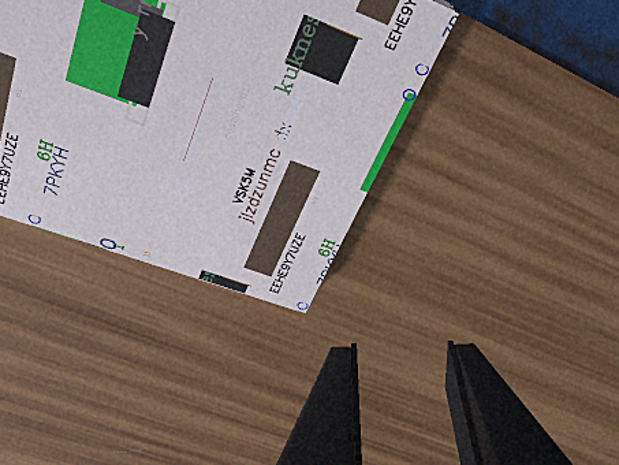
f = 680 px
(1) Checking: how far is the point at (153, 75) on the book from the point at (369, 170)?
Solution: 2.8 inches
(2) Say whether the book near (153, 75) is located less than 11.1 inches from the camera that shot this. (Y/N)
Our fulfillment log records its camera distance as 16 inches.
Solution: N
